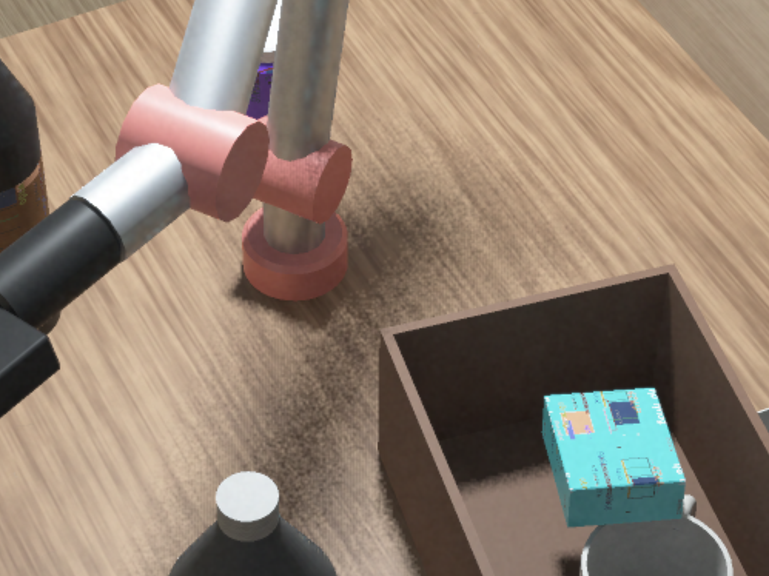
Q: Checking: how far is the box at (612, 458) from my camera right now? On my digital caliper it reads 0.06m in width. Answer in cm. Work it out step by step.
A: Physical size = 6.0 cm (as stated)
Endpoints: (551, 462), (675, 452)
Size in the image = √((675 - 551)² + (462 - 452)²) = 124 px
Focal length ≈ 2240 px
Depth = focal length · physical size / size in the image = 2240 · 6.0 / 124 = 108.4 cm
